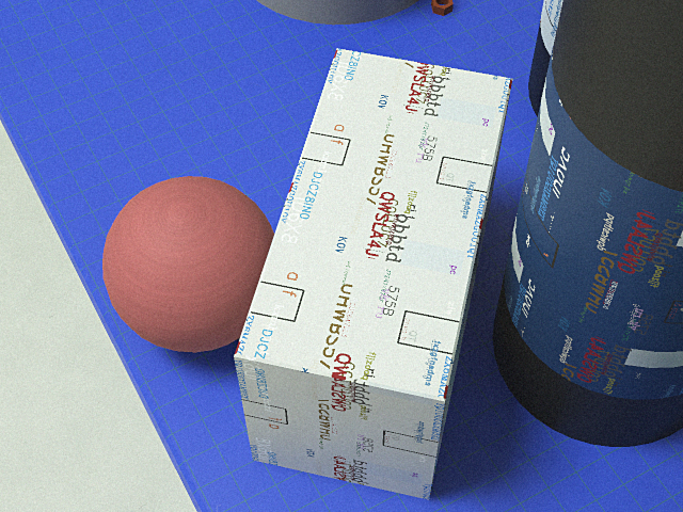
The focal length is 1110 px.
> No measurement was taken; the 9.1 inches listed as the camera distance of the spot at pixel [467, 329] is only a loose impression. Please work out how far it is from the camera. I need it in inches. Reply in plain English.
17.4 inches.
